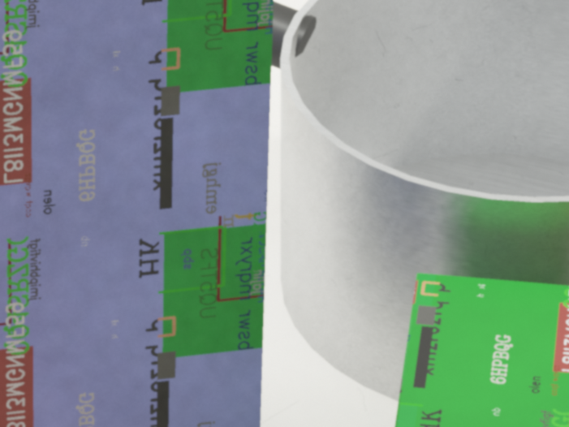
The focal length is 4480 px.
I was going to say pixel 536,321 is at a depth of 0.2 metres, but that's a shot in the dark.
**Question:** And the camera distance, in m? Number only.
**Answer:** 1.48

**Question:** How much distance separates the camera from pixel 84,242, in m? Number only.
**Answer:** 1.39

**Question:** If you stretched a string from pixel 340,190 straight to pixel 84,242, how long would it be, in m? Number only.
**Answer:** 0.16

